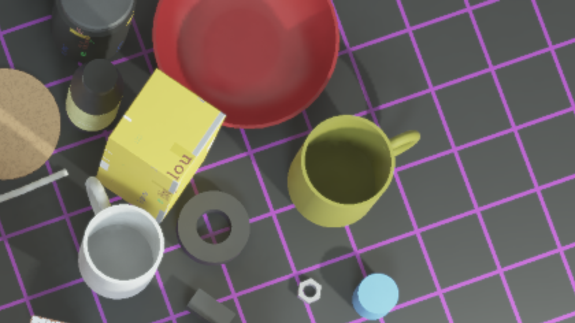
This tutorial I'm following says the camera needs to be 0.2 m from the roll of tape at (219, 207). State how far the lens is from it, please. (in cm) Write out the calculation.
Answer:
Real span ≈ 6.7 cm
Edges: (187, 254), (239, 201)
Span in the image = √((239 − 187)² + (254 − 201)²) = 74 px
Focal length ≈ 3240 px
Depth = focal length × real span ÷ span in the image = 3240 × 6.7 ÷ 74 = 293.4 cm
